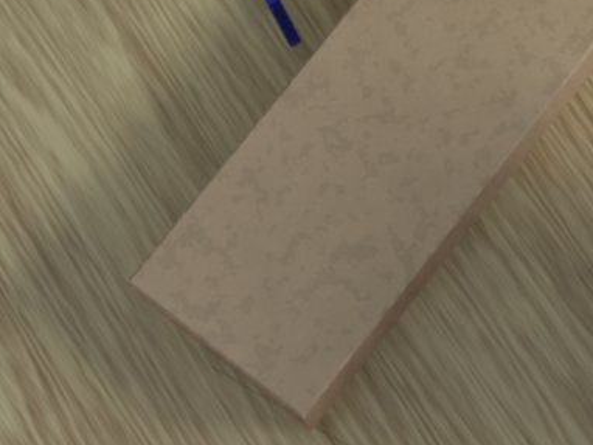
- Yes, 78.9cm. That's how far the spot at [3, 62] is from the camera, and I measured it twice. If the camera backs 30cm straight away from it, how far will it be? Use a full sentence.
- That comes to 108.9cm.
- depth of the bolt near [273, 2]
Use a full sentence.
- The depth of the bolt near [273, 2] is 77.8cm.
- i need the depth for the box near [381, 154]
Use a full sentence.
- The camera sees the box near [381, 154] at a depth of 73.6cm.
